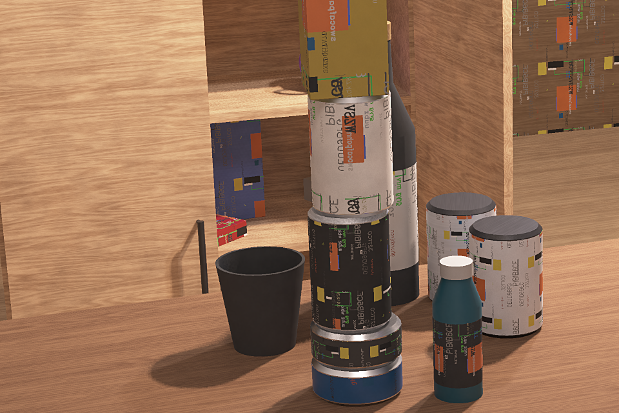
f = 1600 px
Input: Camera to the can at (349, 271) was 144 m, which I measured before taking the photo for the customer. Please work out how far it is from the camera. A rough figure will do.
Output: I think there's been a mix-up: it looks like 144 cm, not 144 m.
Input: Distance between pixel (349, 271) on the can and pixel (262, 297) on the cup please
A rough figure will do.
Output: 16 cm
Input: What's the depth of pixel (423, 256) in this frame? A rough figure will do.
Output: 266 cm
